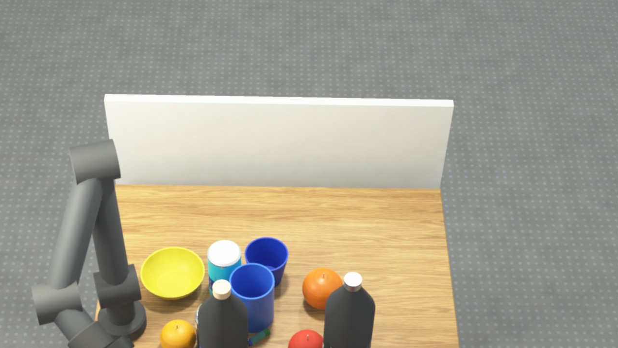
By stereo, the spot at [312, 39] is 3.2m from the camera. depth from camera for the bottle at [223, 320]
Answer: 1.44m.
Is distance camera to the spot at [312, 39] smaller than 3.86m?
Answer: Yes.
